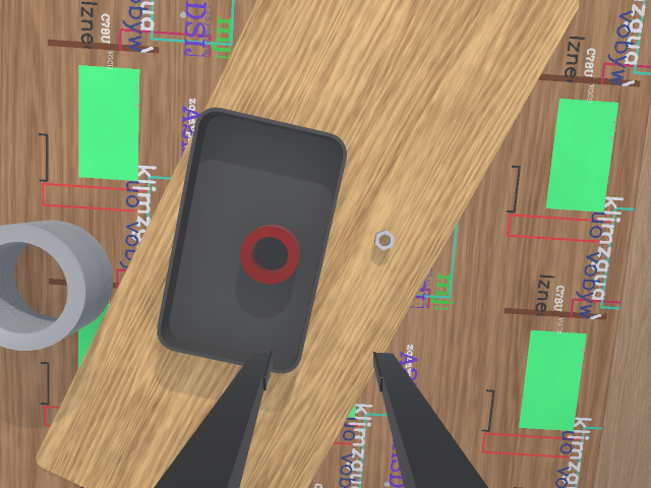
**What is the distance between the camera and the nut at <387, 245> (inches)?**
15.7

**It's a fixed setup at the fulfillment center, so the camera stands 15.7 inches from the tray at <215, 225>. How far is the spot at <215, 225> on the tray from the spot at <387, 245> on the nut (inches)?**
6.1

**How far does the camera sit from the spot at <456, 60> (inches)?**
15.2

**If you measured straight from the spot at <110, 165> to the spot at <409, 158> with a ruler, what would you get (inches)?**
10.4

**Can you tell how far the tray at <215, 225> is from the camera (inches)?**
15.7

